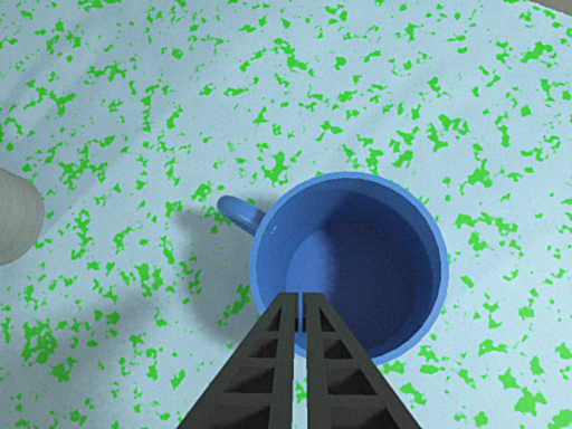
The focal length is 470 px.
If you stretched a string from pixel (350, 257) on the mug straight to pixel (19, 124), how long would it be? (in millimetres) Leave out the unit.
263

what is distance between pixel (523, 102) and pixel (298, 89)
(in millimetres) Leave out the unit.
144

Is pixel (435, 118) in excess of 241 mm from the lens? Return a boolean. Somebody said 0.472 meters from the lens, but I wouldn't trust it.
True

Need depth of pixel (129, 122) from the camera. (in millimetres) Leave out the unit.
334

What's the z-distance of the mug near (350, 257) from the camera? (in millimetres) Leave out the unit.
284

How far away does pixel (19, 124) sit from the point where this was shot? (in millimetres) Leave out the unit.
347

